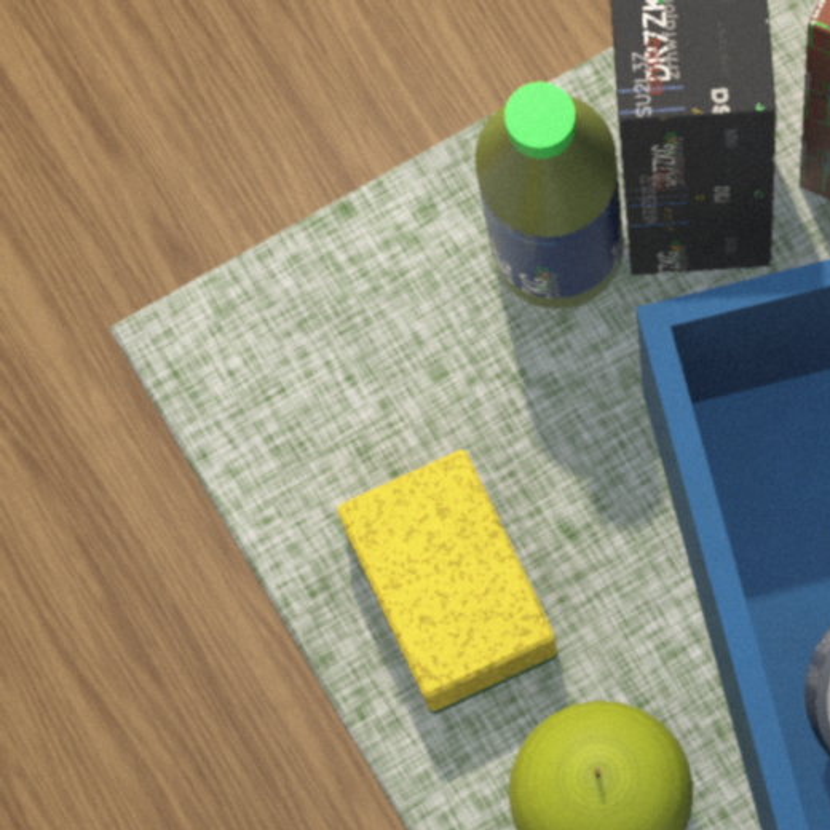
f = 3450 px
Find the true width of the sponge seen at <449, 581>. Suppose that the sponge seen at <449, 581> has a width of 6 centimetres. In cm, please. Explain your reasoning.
True size = 6.0 cm (your figure)
So the width is 6.0 cm.
